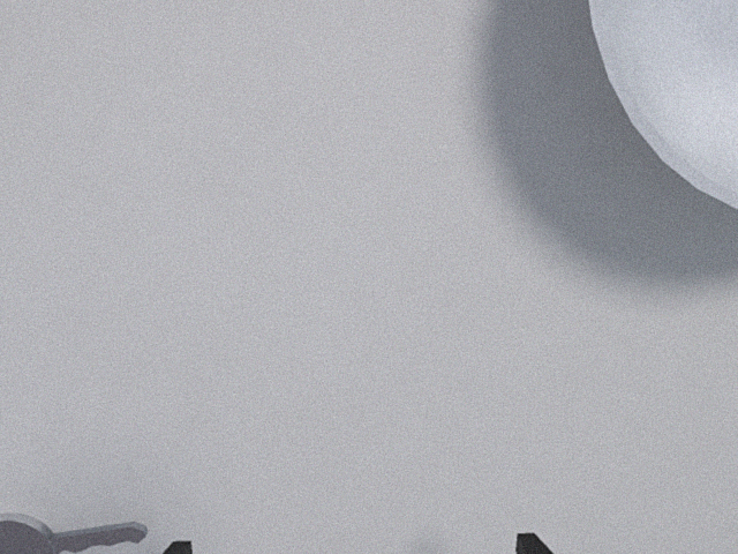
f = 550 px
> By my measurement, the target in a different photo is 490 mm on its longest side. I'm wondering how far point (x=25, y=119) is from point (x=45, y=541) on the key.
125 mm
